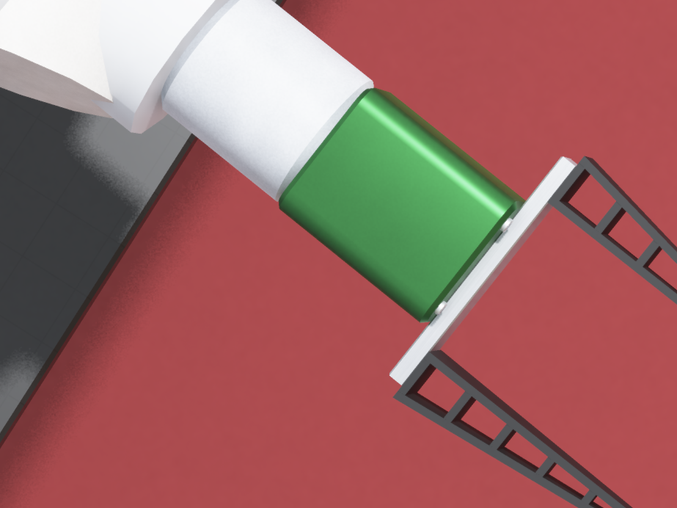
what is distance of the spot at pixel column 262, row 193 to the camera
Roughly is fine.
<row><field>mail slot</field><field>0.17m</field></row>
2.2m
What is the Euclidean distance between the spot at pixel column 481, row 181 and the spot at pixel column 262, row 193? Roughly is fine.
0.9m
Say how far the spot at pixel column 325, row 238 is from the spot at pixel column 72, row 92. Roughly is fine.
0.1m
